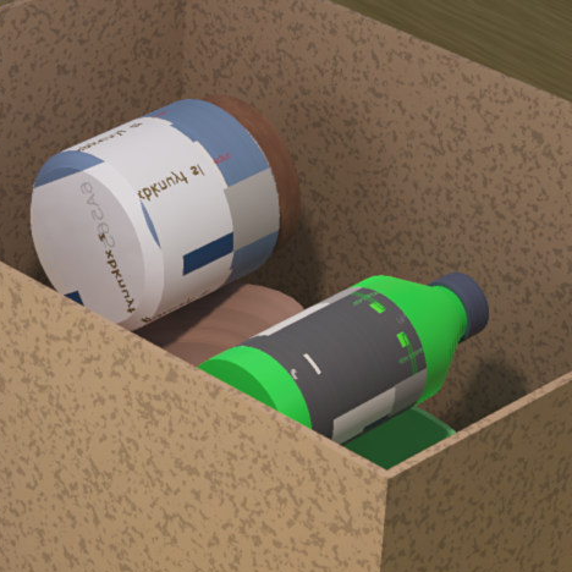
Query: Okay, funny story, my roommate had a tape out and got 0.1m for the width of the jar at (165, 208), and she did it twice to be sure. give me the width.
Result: 0.1m
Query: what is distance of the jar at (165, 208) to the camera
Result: ~1.56m
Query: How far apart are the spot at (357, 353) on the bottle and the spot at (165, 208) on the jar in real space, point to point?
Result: ~0.15m
